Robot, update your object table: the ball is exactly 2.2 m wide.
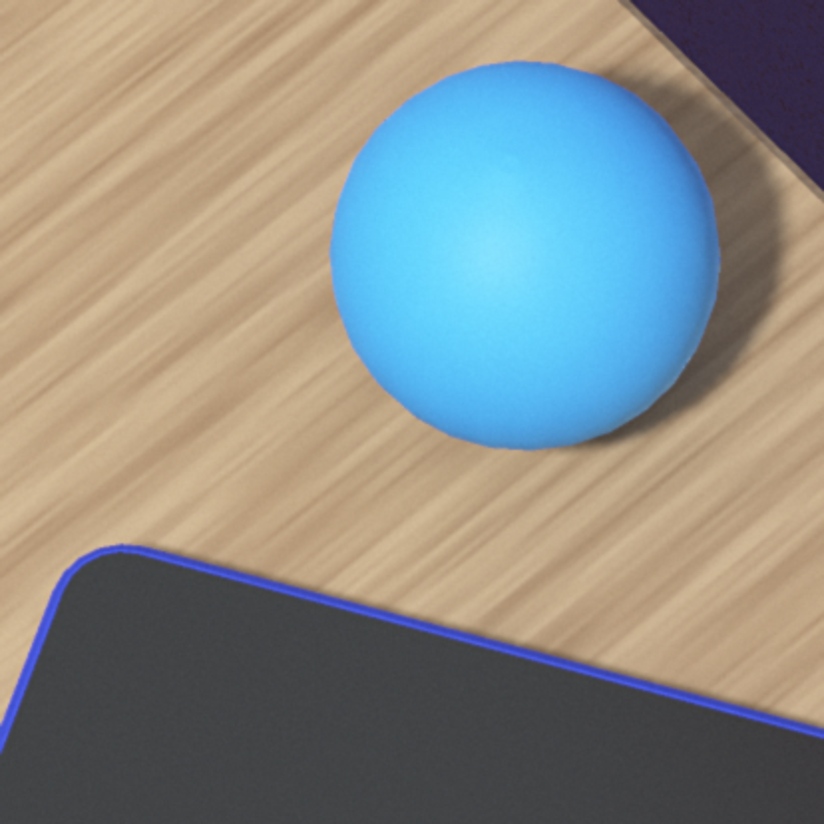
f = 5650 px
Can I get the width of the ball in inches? That 2.2 m doesn't fit this picture. I'd estimate 2.2 inches.
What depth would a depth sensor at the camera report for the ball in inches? approximately 31.3 inches
